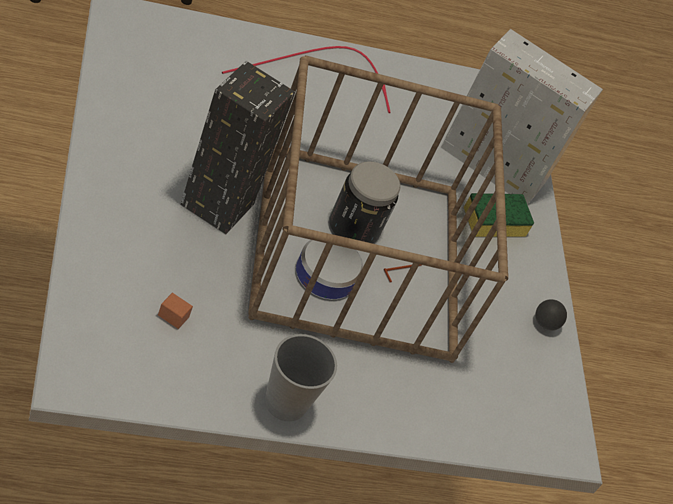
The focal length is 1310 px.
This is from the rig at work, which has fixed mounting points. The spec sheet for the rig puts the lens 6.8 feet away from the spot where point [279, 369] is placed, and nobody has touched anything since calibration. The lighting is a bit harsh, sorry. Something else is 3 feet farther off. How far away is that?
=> 9.8 feet
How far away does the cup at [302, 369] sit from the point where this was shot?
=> roughly 7.2 feet
